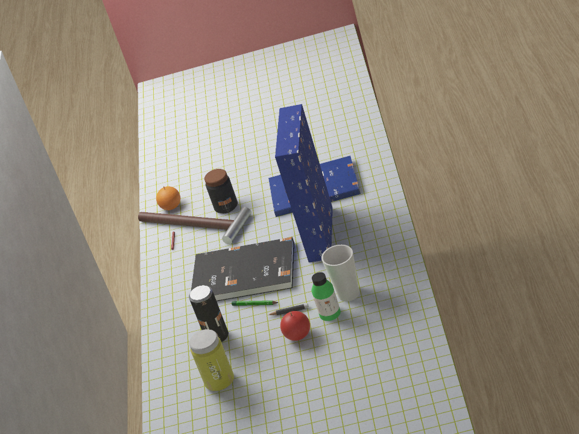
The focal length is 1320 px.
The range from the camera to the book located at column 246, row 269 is 3.04 m.
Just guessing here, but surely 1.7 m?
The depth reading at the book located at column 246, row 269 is 3.04 m.
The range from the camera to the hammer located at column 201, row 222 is 3.22 m.
